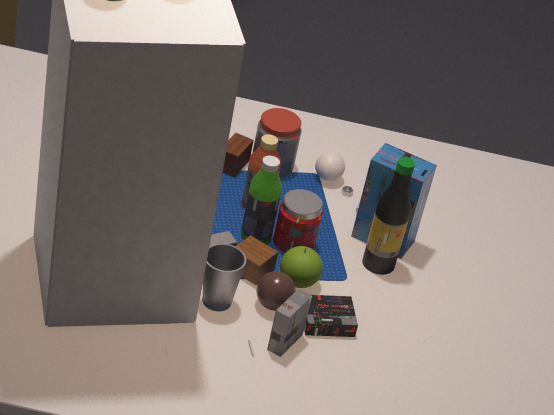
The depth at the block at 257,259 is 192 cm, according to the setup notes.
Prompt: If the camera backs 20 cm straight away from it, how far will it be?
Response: 212 cm.

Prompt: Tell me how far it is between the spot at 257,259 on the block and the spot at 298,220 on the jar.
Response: Roughly 8 cm.

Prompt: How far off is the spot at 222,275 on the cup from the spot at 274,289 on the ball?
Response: Roughly 8 cm.

